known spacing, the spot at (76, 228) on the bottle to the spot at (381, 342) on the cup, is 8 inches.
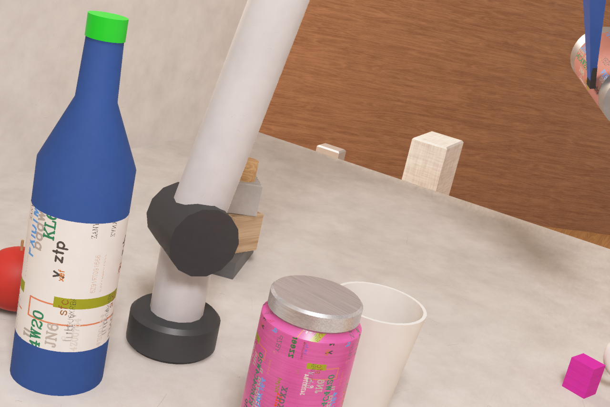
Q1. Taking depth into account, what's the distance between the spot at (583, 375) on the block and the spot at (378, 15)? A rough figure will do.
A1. 95 inches

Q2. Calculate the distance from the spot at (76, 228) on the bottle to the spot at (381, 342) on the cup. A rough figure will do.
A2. 8 inches

